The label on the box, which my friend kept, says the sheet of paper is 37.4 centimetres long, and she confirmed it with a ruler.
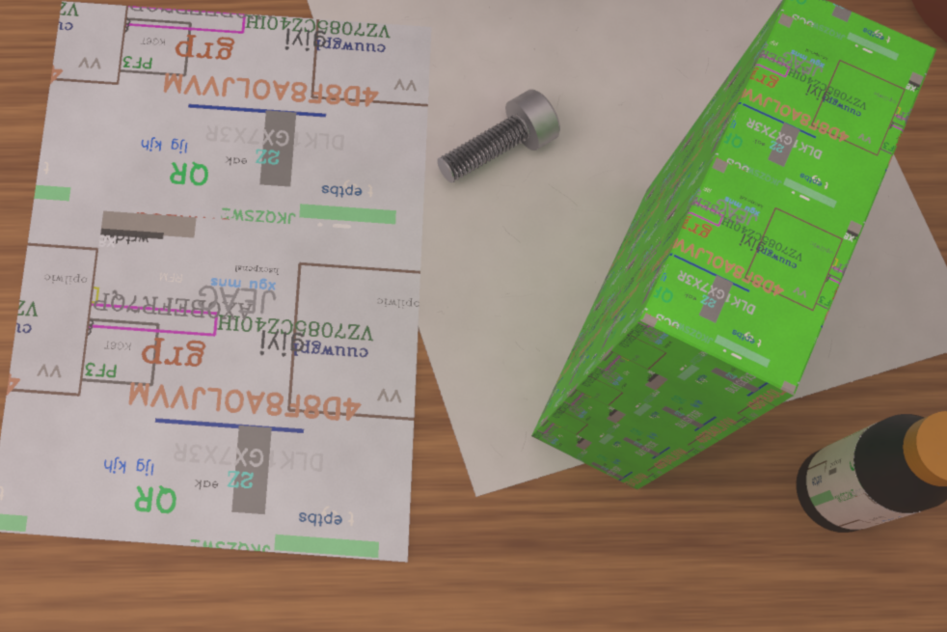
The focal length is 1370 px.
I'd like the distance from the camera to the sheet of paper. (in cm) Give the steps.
True size = 37.4 cm (given)
Edges: (197, 545), (235, 13)
Size in pixels = sqrt((235 - 197)**2 + (545 - 13)**2) = 533 px
Depth = focal length * true size / size in pixels = 1370 * 37.4 / 533 = 96.1 cm
